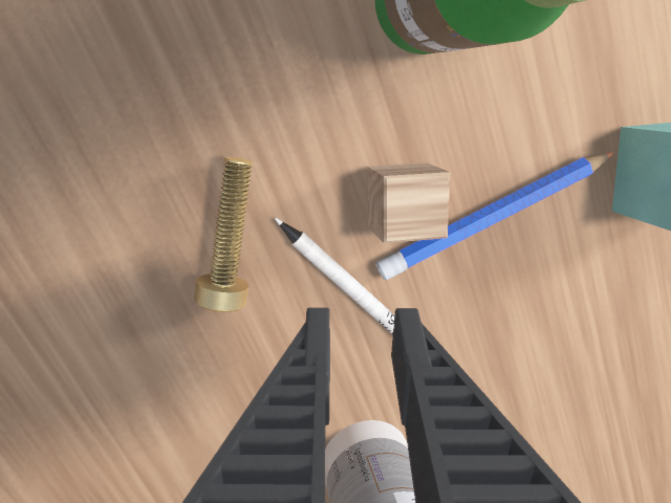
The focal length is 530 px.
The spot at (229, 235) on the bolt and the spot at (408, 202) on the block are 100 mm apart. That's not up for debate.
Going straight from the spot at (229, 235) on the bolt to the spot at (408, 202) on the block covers 100 mm.
